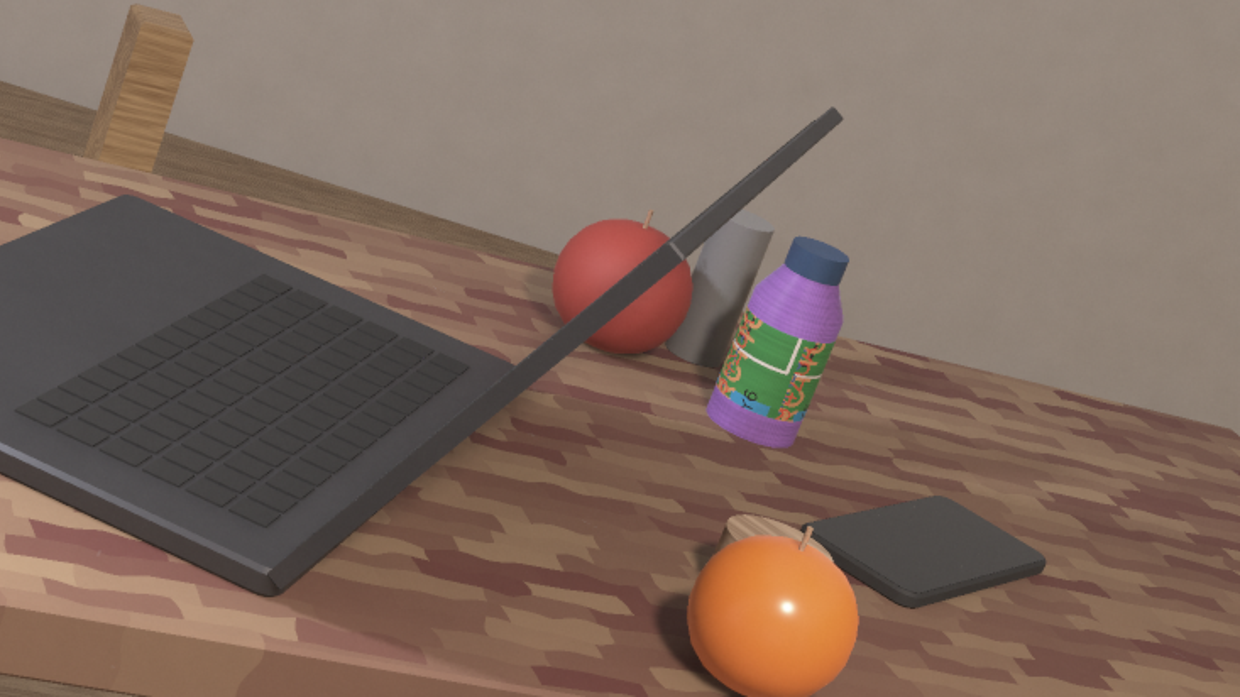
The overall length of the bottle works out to 11 centimeters.
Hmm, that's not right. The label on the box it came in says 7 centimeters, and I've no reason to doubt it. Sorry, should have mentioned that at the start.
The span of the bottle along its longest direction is 7 centimeters.
